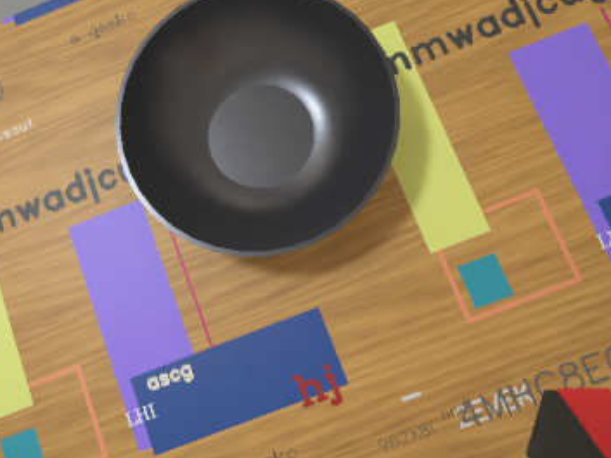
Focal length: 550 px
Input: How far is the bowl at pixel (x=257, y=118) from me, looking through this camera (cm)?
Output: 36.8 centimetres
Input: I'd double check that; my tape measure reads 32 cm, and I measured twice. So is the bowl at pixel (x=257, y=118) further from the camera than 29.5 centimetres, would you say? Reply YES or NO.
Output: YES
